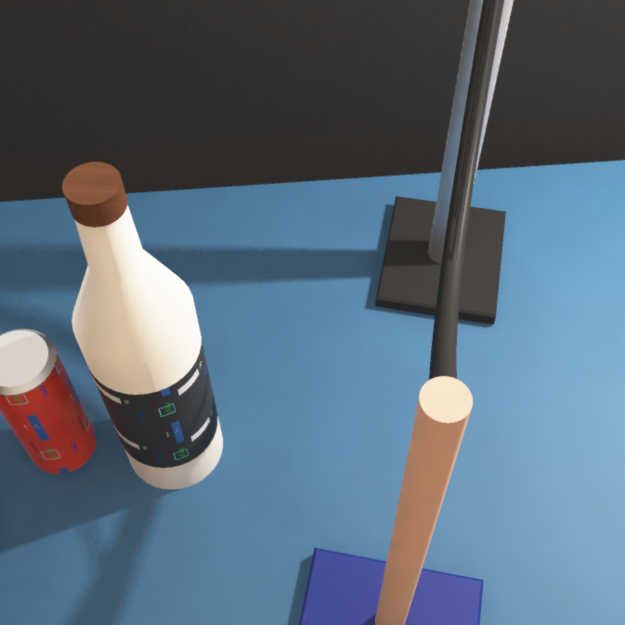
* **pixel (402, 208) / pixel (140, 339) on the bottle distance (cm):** 37.7
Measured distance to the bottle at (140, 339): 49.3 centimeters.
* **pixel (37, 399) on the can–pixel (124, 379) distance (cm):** 8.9
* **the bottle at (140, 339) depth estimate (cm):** 49.3
